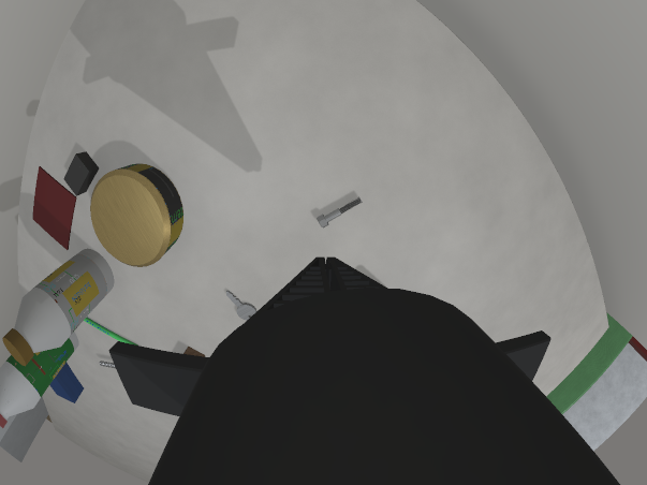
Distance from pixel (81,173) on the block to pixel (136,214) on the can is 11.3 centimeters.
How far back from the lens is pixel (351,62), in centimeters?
22.8 centimeters
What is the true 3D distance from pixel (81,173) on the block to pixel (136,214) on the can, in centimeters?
11.3 centimeters
